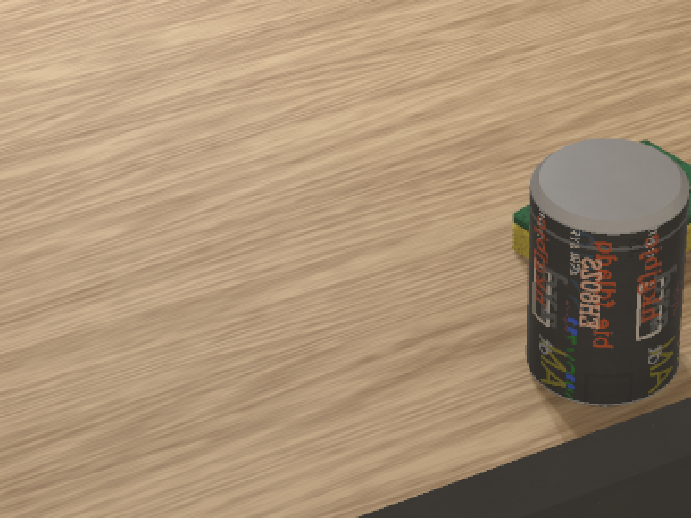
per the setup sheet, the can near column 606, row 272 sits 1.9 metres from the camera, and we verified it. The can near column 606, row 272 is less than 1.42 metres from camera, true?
No.
